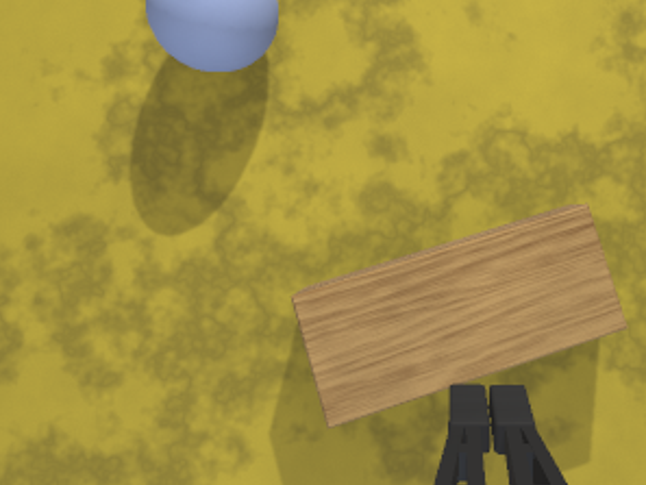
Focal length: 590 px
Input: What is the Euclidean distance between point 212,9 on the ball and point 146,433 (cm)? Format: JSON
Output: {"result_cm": 20.1}
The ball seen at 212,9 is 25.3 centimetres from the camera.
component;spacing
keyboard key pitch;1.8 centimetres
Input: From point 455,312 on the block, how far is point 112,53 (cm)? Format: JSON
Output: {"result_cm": 21.3}
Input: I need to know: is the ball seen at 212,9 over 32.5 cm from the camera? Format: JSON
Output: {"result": false}
